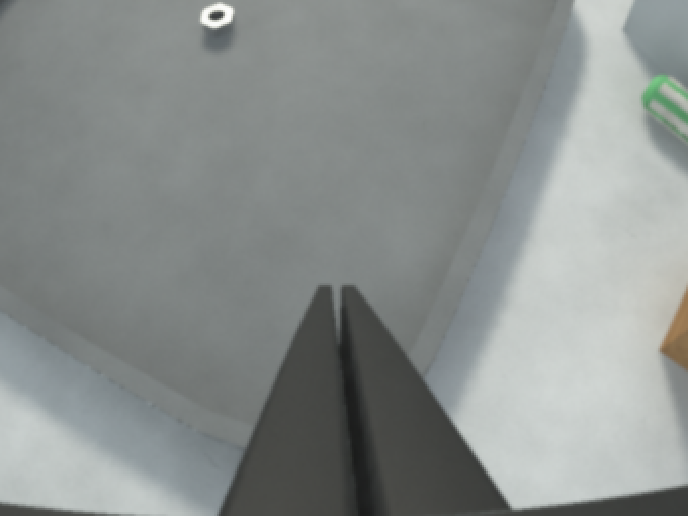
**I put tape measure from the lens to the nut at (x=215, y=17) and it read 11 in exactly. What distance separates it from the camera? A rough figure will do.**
11 in

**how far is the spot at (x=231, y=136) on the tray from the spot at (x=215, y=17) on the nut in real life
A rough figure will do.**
3 in

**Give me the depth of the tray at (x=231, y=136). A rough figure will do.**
10 in

